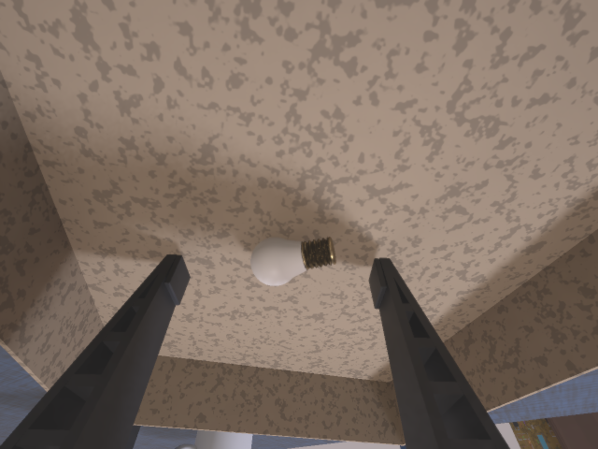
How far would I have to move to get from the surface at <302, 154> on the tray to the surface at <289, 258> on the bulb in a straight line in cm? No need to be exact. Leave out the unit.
4
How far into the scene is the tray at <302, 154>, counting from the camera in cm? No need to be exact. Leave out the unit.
10
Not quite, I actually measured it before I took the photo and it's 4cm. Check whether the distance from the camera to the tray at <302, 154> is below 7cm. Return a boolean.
True
